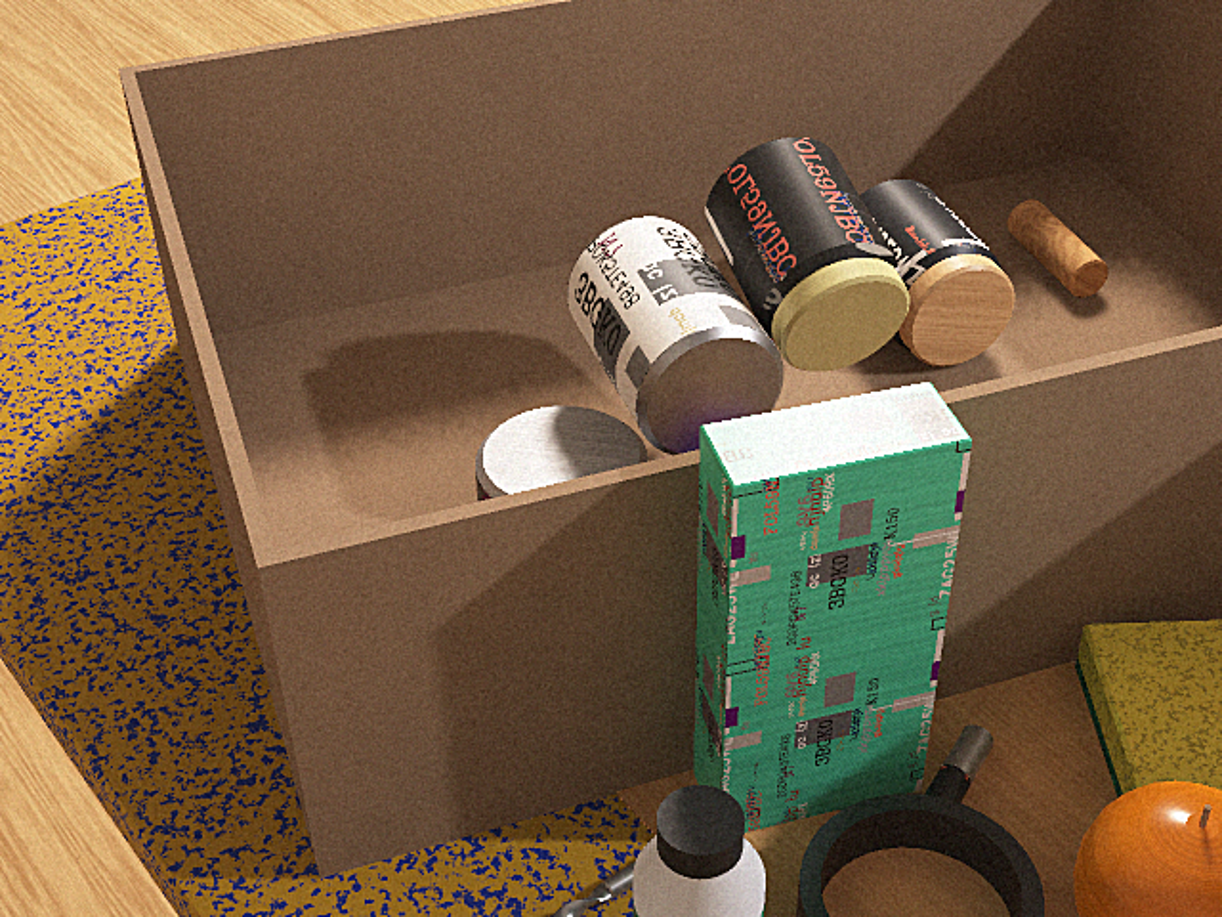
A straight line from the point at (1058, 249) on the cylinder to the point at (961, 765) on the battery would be 397 mm long.
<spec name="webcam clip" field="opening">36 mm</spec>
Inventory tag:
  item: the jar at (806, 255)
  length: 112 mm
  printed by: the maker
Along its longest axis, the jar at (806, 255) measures 112 mm.
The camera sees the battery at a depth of 710 mm.
